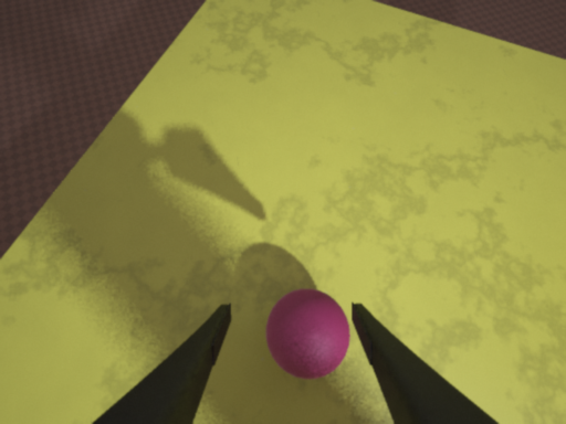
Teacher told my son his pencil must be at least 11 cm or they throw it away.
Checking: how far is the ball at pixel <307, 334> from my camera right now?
approx. 17.6 cm
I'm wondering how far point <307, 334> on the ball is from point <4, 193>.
approx. 147.2 cm
